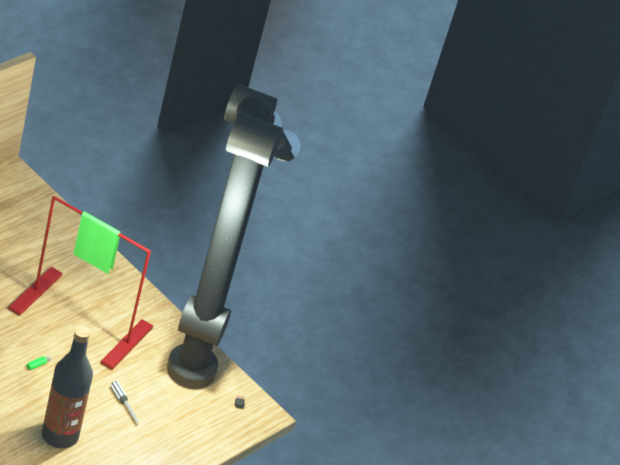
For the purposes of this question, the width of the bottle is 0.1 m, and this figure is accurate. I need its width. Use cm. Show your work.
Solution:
Actual size ≈ 10.0 cm (from the question)
There's nothing to calculate: the width is 10.0 cm.
